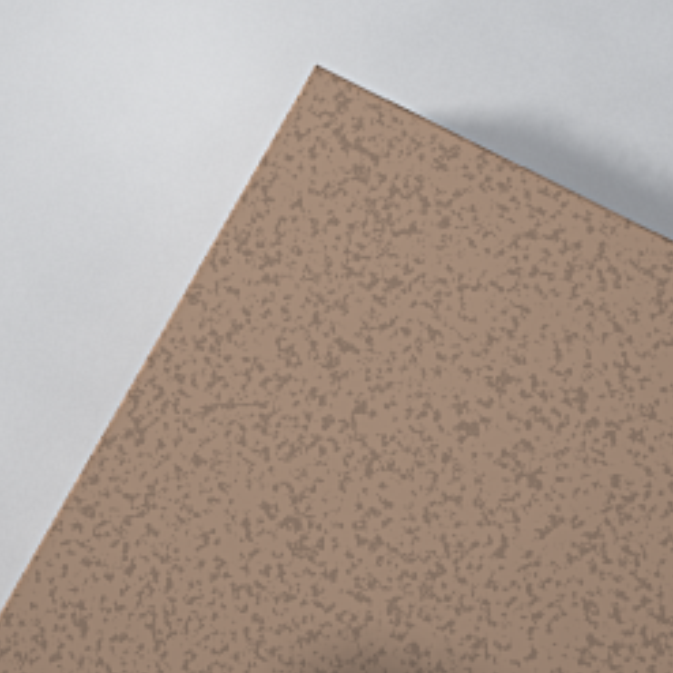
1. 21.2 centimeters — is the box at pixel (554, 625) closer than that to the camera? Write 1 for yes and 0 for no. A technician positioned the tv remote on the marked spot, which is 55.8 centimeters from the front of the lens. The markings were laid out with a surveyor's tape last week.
1
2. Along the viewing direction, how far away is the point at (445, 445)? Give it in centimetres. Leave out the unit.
16.1
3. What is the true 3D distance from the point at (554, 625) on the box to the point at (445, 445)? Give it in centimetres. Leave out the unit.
3.3
